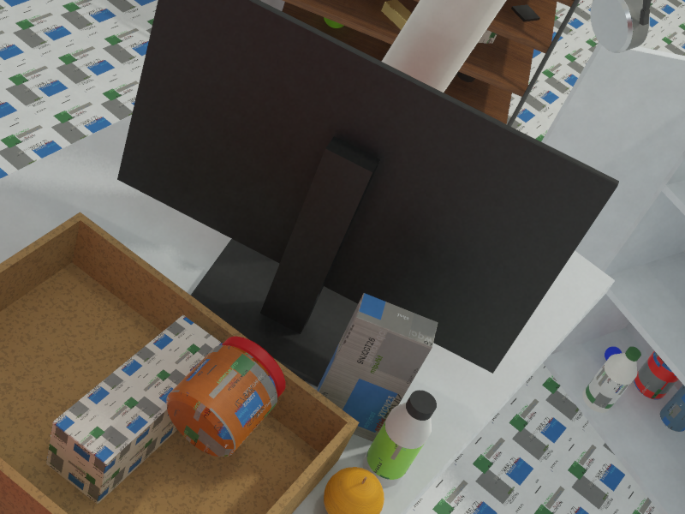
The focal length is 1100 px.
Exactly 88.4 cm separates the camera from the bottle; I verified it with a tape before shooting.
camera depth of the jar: 81.1 cm.
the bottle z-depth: 88.4 cm.
